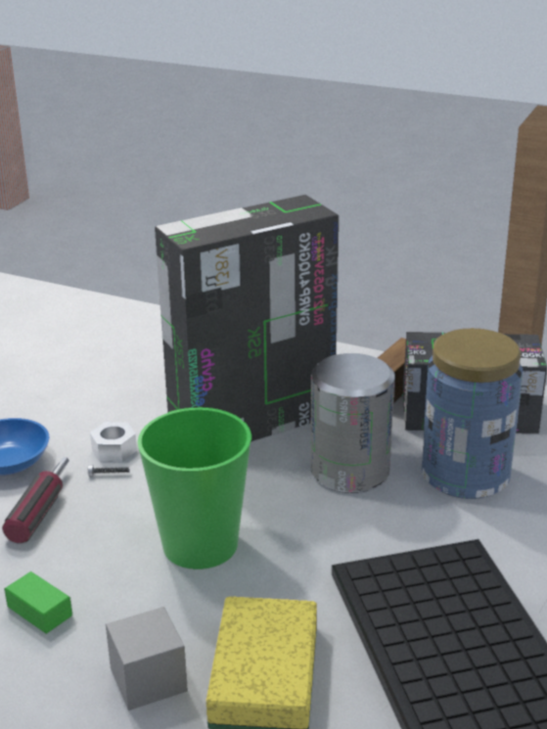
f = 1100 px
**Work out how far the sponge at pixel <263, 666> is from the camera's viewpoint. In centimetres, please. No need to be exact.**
78 cm

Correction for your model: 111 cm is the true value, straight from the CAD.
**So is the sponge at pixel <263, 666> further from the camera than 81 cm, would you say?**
yes

